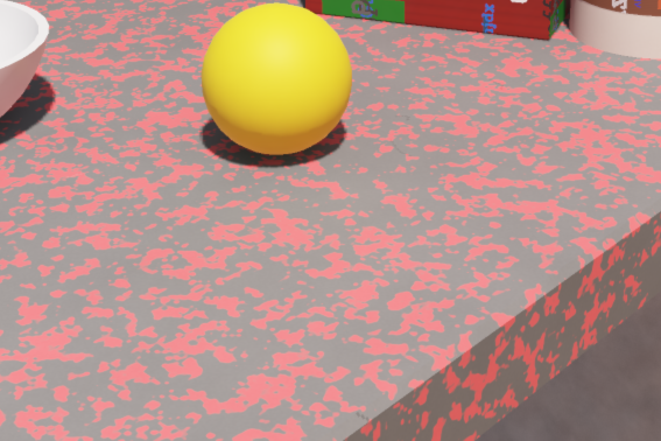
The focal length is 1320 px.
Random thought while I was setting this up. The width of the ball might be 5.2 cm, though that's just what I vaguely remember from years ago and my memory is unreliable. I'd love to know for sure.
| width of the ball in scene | 4.1 cm. |
